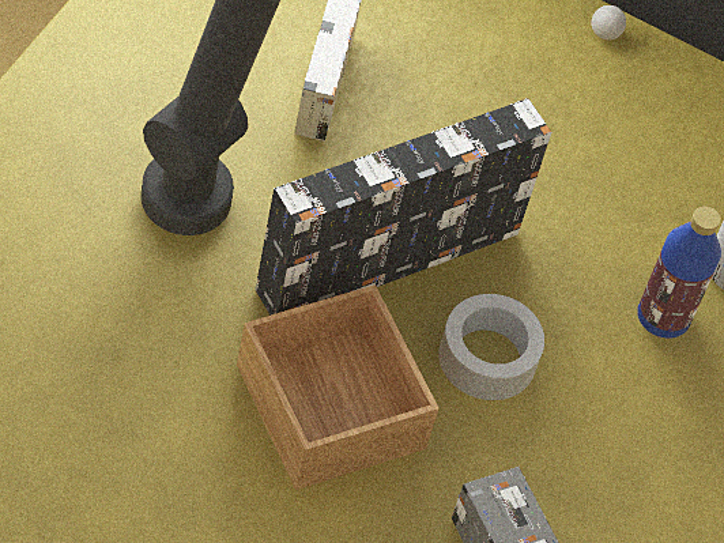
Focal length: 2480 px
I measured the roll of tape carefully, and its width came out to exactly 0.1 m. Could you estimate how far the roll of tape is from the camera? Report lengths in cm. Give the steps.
Real size = 10.0 cm (given)
Edges: (445, 330), (537, 364)
Size in pixels = √((537 − 445)² + (364 − 330)²) = 98 px
Depth = focal length × real size ÷ size in pixels = 2480 × 10.0 ÷ 98 = 253.1 cm
